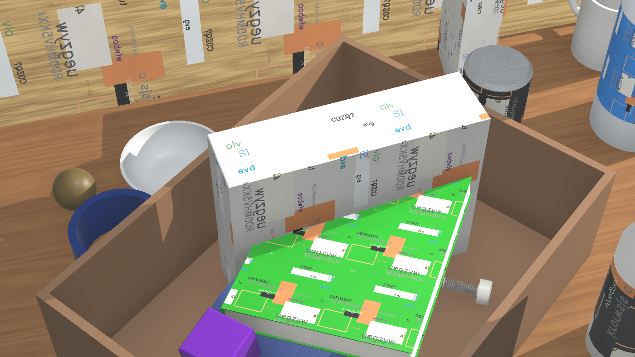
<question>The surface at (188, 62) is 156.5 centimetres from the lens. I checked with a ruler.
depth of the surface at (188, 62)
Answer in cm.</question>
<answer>156.5 cm</answer>
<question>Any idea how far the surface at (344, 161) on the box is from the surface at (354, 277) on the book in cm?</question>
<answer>approx. 10.3 cm</answer>
